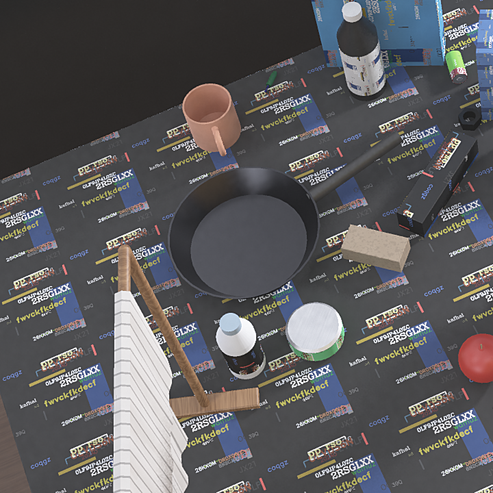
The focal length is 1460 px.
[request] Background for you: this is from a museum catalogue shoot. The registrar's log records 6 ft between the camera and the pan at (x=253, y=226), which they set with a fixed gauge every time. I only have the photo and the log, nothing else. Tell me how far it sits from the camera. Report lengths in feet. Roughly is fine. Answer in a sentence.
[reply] That's given as 6 ft.
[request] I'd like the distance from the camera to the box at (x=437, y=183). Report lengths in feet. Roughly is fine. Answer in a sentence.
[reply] The camera is 6 ft from the box at (x=437, y=183).
